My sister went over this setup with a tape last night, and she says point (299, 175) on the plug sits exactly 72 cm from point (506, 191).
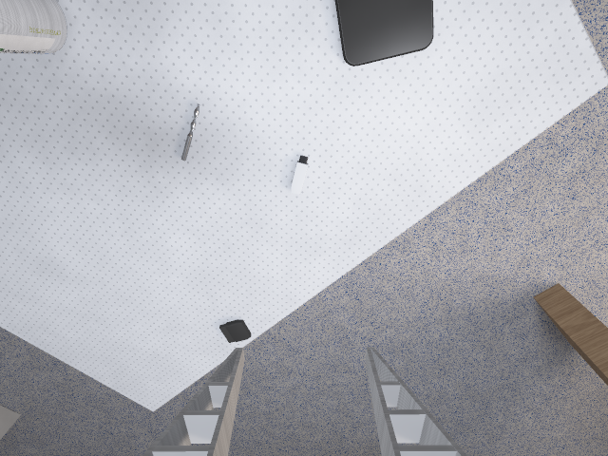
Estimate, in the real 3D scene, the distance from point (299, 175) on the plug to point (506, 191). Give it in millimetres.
720 mm

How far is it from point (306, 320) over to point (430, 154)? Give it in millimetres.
about 818 mm

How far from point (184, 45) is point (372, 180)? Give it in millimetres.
about 168 mm

